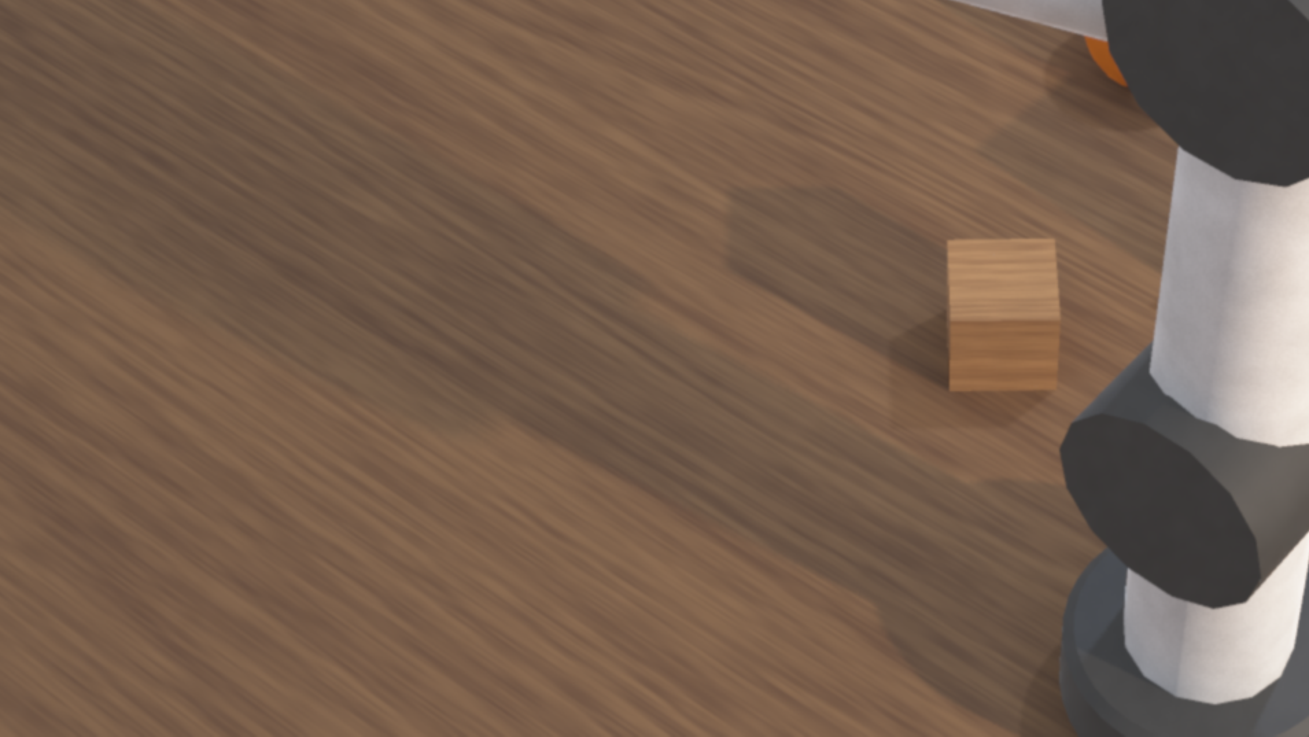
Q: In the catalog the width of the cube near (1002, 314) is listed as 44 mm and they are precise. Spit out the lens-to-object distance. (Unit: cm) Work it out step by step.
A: Real span ≈ 4.4 cm (your figure)
Opposite edges: (947, 314), (1059, 314)
Apparent span = 1059 - 947 = 112 px
Focal length ≈ 2820 px
Depth = focal length · real span / apparent span = 2820 · 4.4 / 112 = 110.8 cm
